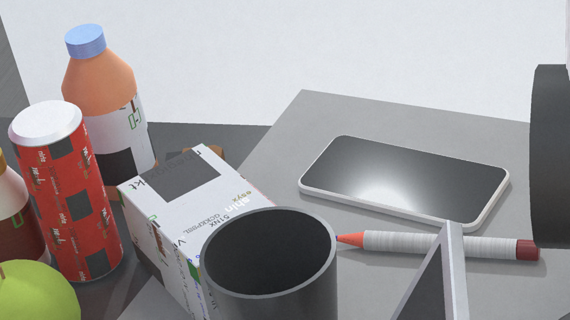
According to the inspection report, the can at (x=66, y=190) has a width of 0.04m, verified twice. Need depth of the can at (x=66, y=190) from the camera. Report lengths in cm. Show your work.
True span = 4.0 cm (as stated)
Endpoints: (32, 203), (102, 179)
Span in pixels = sqrt((102 - 32)**2 + (203 - 179)**2) = 74 px
Focal length ~ 1260 px
Distance from the camera = focal length * true span / span in pixels = 1260 * 4.0 / 74 = 68.1 cm
